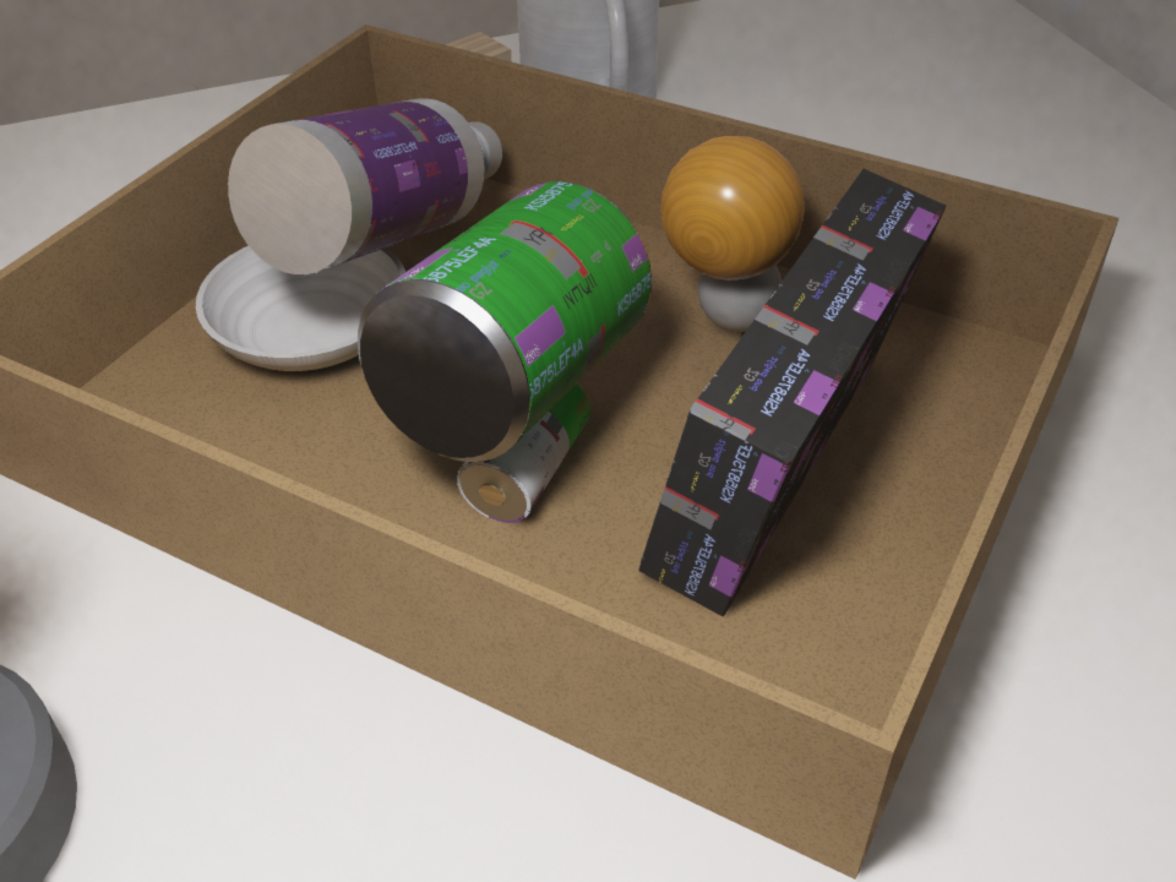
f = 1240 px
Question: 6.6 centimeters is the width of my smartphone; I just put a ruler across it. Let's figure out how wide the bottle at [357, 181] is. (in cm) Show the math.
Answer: Depth ≈ 53.4 cm
Opposite edges: (354, 110), (379, 249)
Span in pixels = √((379 − 354)² + (249 − 110)²) = 141 px
Real span = depth × span in pixels / focal length = 53.4 × 141 / 1240 = 6.1 cm
